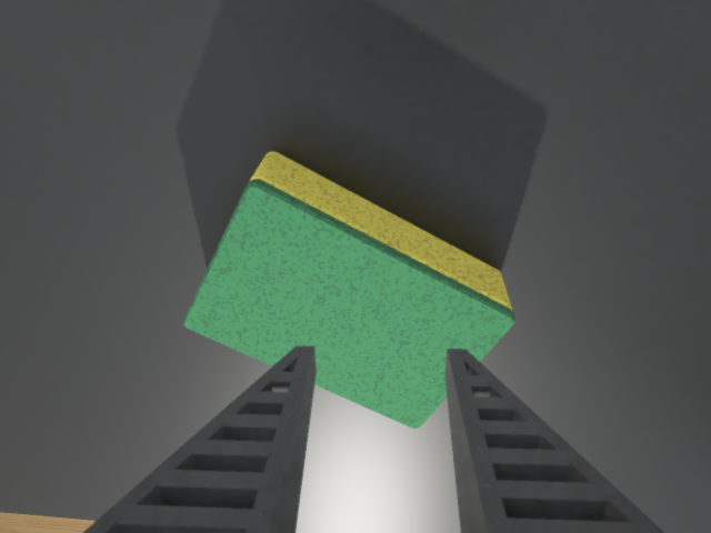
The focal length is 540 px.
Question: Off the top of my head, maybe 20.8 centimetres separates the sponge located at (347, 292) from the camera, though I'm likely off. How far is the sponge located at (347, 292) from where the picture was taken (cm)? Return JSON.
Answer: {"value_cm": 20.2}

